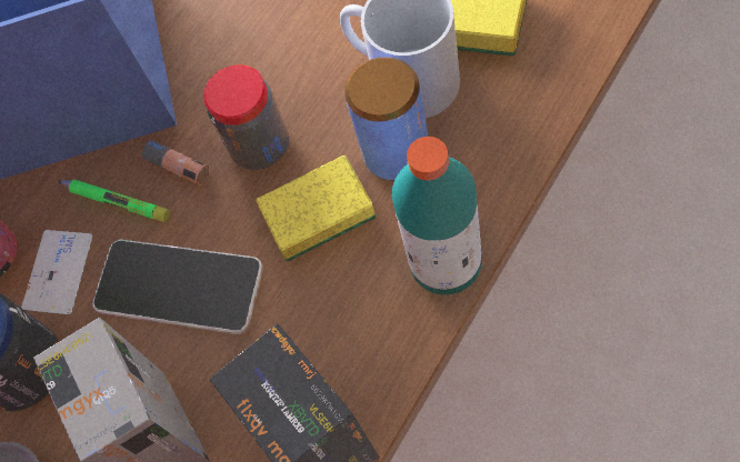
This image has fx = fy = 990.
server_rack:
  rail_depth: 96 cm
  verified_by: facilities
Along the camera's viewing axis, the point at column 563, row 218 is 156.9 cm out.
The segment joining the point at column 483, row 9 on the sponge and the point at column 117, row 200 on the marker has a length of 41.3 cm.
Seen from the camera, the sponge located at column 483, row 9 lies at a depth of 98.4 cm.
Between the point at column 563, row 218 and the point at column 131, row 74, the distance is 84.5 cm.
